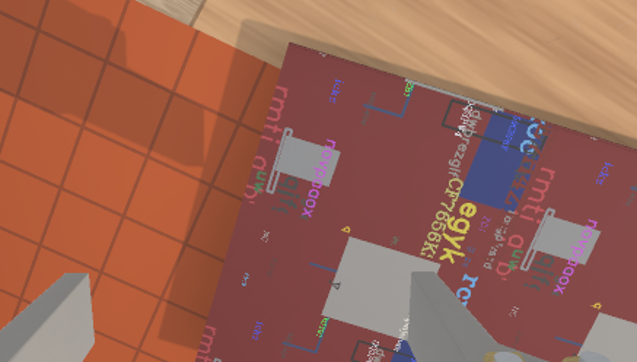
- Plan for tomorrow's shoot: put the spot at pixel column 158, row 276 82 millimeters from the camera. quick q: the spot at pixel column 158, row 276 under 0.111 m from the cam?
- No.
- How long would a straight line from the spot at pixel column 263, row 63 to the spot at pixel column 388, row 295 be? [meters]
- 0.1 m.
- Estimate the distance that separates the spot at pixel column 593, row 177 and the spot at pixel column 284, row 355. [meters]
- 0.132 m.
